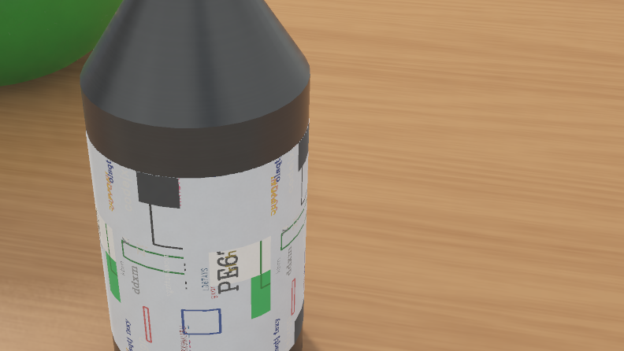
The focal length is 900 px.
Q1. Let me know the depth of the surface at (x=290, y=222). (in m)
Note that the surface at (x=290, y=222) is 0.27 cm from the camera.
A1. About 0.27 m, going by the photo. Is 0.27 cm a typo?

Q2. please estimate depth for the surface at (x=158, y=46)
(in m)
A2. It's about 0.234 m away.

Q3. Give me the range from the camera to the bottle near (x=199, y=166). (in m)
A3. Depth: 0.24 m.

